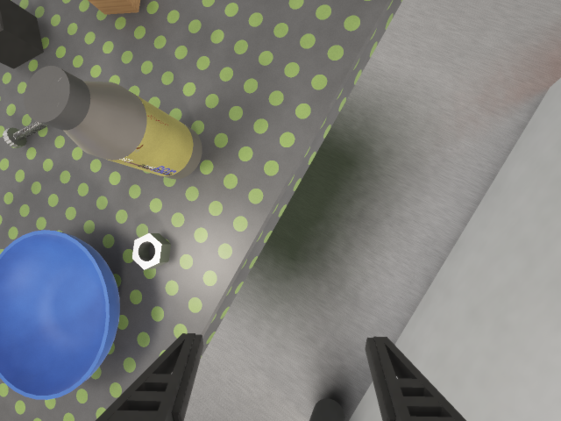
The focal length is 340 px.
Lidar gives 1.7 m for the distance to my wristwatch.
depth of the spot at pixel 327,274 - 1.008 m.
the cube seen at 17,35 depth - 0.318 m.
